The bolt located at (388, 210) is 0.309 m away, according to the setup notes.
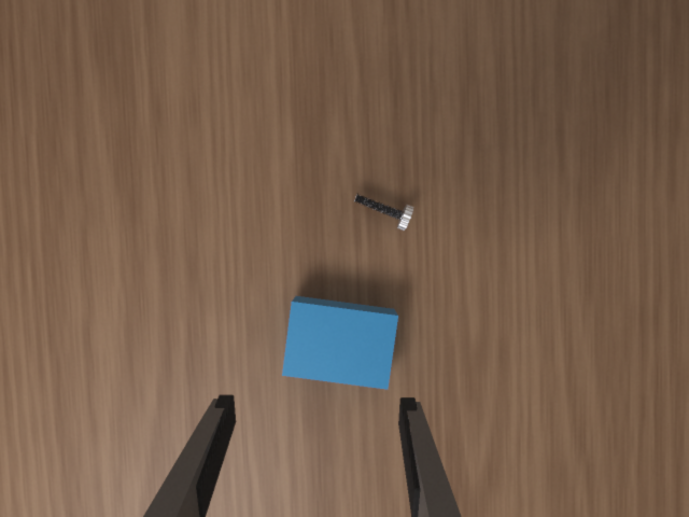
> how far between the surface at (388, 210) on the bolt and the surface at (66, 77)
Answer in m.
0.225 m
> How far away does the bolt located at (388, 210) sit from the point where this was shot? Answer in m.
0.309 m
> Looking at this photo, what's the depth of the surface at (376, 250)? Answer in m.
0.321 m
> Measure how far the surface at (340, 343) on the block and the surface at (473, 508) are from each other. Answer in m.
0.152 m
